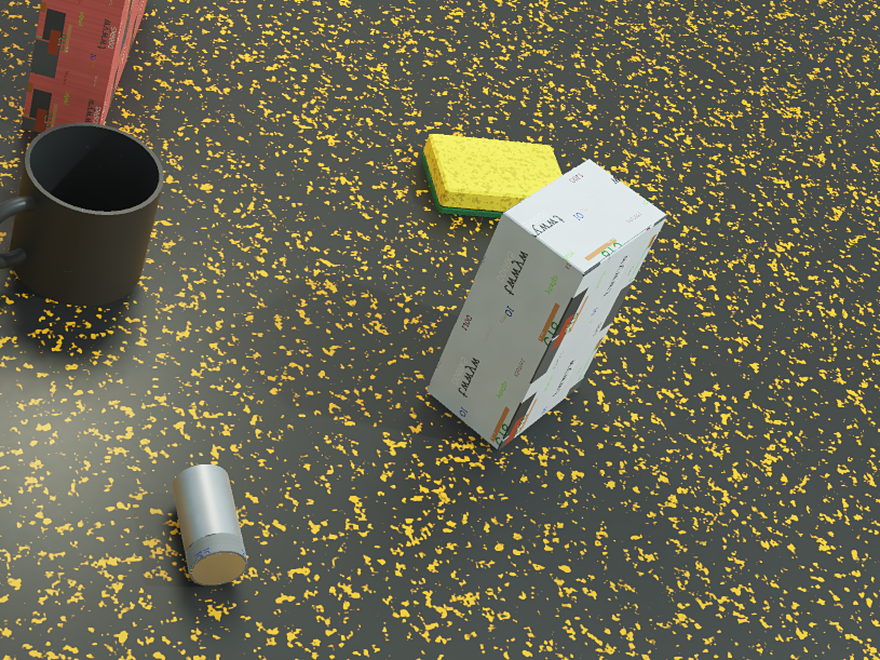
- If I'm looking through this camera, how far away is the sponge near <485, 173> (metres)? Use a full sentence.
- The sponge near <485, 173> has a depth from the camera of 1.224 m.
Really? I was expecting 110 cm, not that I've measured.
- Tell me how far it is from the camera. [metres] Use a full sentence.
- The sponge near <485, 173> has a depth from the camera of 1.224 m.
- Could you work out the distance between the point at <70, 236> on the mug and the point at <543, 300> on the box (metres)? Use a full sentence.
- A string stretched from the point at <70, 236> on the mug to the point at <543, 300> on the box would measure 0.291 m.
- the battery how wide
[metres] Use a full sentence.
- Edge to edge, the battery spans 0.032 m.
